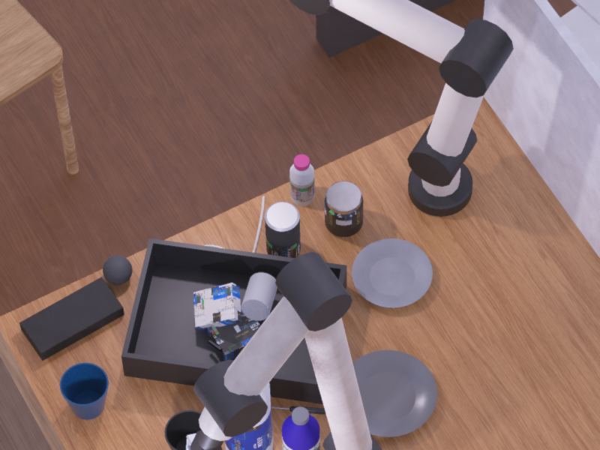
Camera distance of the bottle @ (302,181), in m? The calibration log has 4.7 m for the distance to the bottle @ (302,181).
The depth is 4.7 m.
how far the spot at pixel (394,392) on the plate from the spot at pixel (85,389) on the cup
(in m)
I get 0.6 m.
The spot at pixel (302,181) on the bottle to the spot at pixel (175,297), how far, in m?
0.3 m
